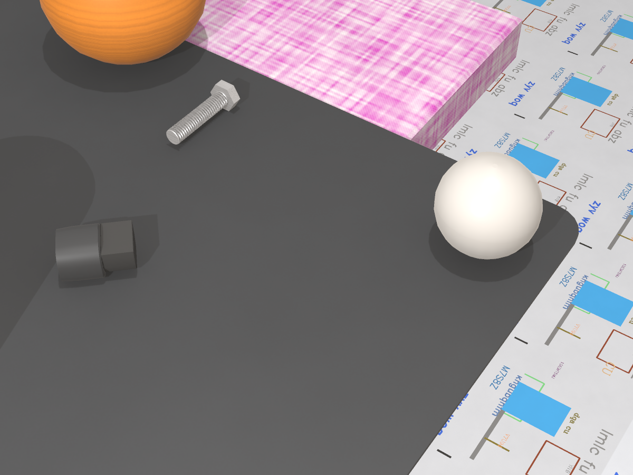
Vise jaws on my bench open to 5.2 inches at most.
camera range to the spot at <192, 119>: 18.3 inches
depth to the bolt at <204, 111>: 18.5 inches
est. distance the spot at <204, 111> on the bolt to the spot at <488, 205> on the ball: 5.8 inches
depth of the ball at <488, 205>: 15.3 inches
